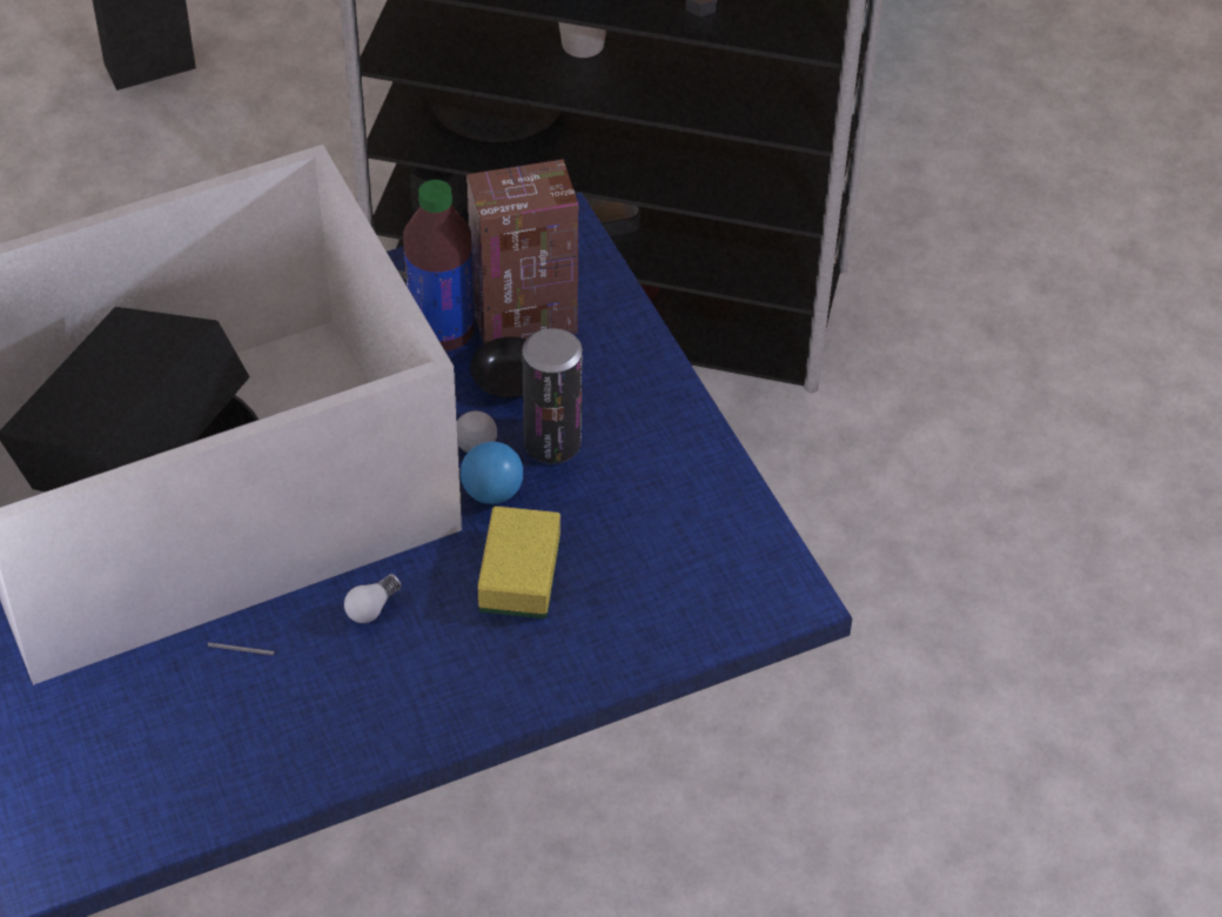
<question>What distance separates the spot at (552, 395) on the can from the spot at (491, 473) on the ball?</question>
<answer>0.09 m.</answer>
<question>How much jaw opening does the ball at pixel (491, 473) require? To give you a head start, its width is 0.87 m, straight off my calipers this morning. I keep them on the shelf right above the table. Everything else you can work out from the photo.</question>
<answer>0.87 m can't be right. It looks like about 0.05 m.</answer>
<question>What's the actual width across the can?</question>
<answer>0.05 m.</answer>
